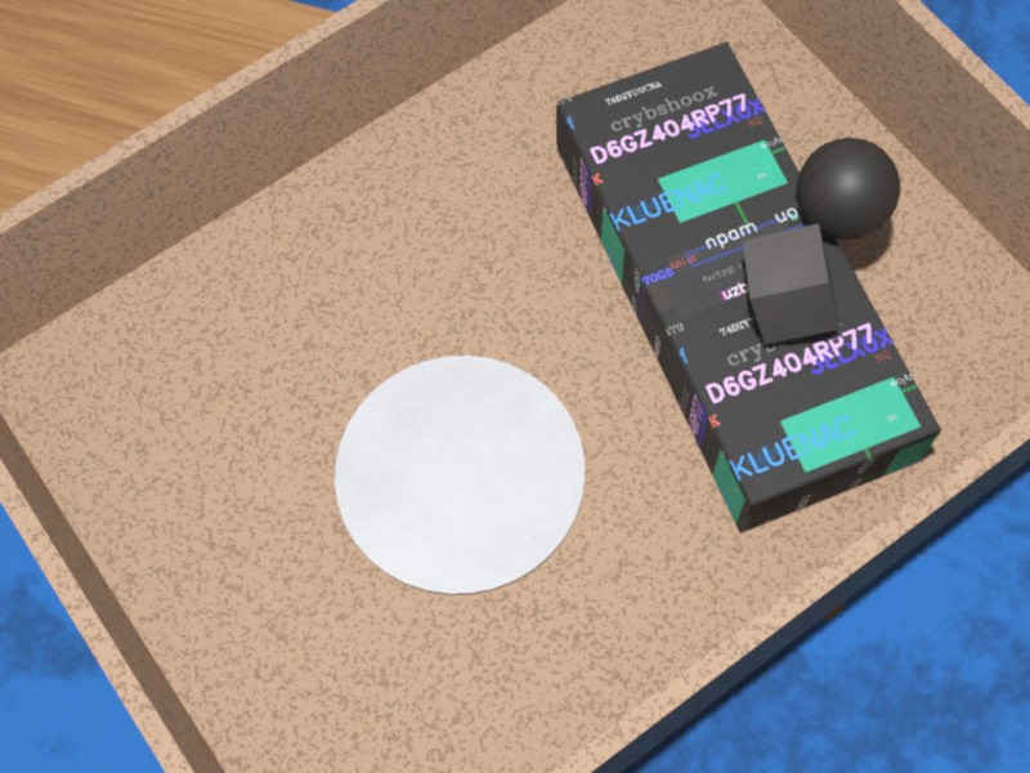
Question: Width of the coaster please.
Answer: Approx. 100 millimeters.

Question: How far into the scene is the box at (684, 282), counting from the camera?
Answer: Approx. 560 millimeters.

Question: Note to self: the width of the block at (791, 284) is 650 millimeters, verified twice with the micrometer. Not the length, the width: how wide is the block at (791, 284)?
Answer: Roughly 30 millimeters. The 650 millimeters figure must have the wrong number or unit.

